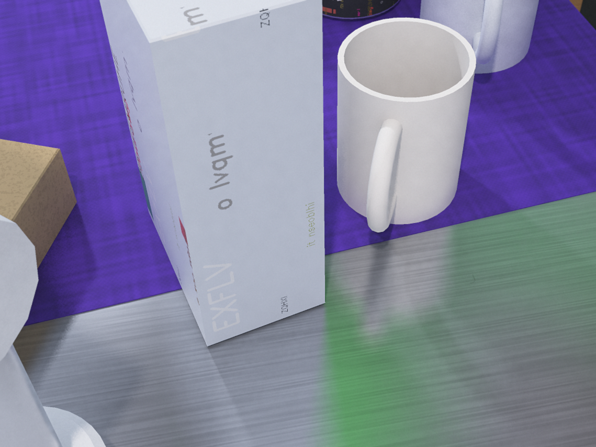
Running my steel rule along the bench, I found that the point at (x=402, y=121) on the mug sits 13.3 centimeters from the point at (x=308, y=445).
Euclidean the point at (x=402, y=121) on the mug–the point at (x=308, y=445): 13.3 centimeters.
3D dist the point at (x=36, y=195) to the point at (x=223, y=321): 10.1 centimeters.
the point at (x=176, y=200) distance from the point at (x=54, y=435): 8.6 centimeters.
